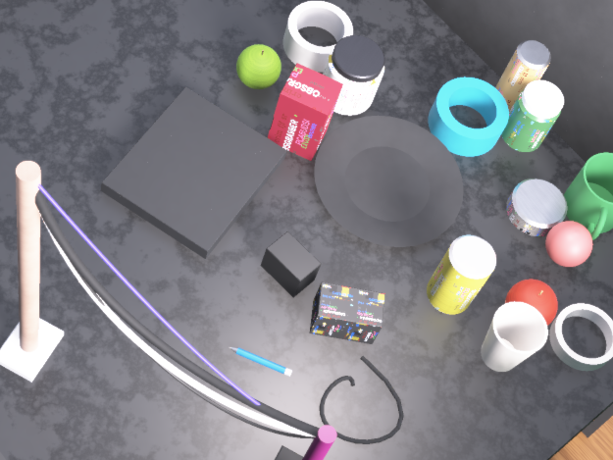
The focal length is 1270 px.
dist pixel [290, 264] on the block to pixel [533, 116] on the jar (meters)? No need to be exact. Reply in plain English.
Somewhere around 0.4 m.
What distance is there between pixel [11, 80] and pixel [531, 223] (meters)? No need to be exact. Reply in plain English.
Somewhere around 0.8 m.
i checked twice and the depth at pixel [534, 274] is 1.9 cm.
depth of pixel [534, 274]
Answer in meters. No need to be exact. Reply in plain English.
1.9 cm can't be right. It looks like about 1.9 m.
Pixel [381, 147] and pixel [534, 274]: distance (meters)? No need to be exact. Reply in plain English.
About 0.3 m apart.
